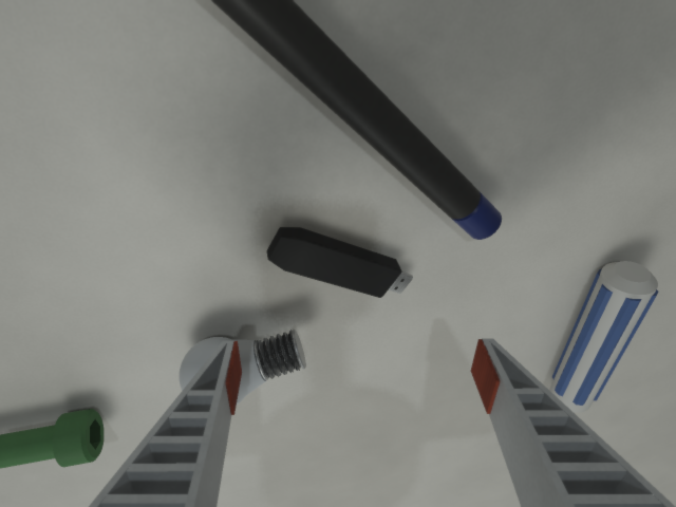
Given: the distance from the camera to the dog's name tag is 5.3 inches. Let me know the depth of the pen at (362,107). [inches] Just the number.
4.1
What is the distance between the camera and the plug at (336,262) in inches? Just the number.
5.4
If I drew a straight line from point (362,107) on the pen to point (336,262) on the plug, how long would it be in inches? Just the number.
1.9
